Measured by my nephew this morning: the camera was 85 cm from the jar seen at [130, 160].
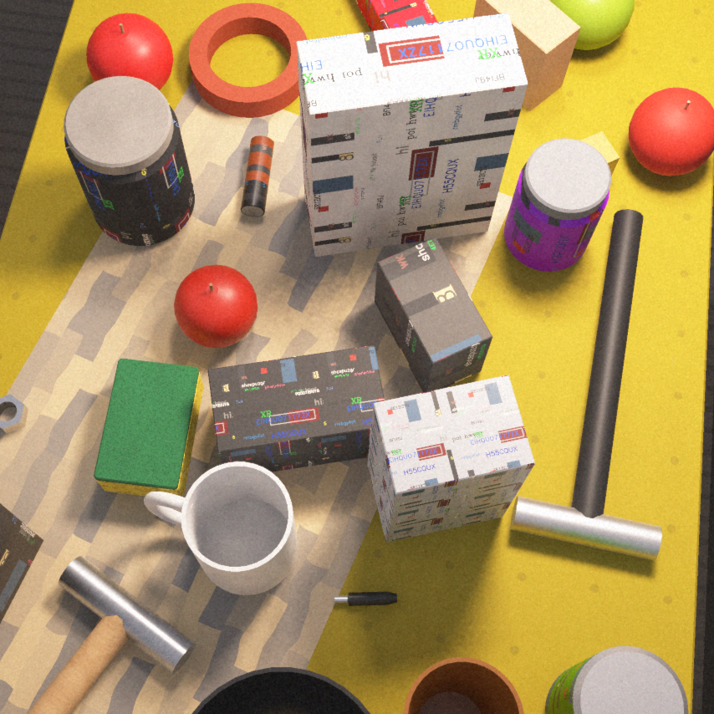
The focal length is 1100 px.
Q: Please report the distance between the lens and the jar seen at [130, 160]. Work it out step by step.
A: Distance = 85.0 cm (given)
So the depth is 85.0 cm.
